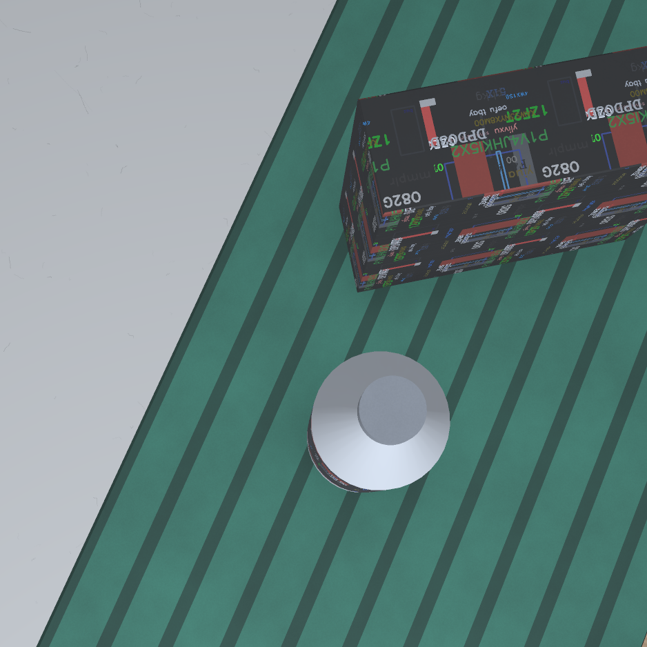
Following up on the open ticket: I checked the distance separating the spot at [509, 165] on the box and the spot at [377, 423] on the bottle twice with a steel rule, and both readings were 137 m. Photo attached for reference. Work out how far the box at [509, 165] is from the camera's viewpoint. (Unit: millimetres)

about 517 millimeters

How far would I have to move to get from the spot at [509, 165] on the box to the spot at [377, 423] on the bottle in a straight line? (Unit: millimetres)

Roughly 137 millimeters. The 137 m figure must have the wrong number or unit.

